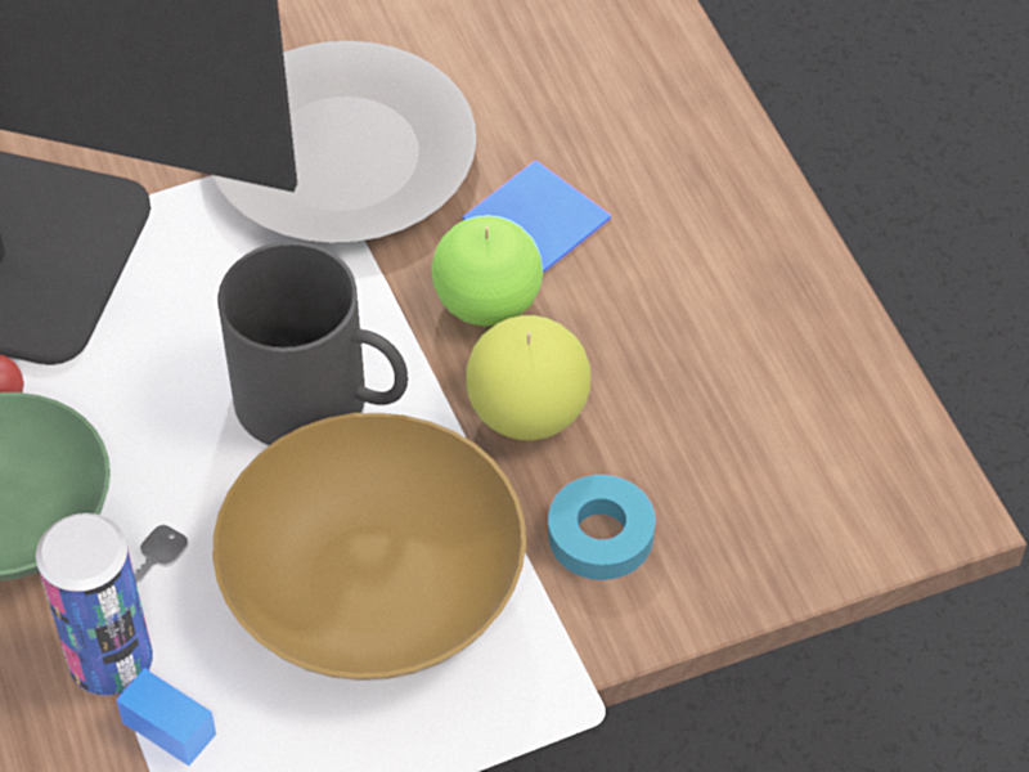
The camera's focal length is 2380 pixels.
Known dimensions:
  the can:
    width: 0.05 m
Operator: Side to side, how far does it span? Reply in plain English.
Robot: 0.05 m
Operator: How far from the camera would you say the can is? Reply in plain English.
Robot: It's 1.34 m away.
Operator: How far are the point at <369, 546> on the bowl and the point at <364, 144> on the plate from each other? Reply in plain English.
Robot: I get 0.34 m.
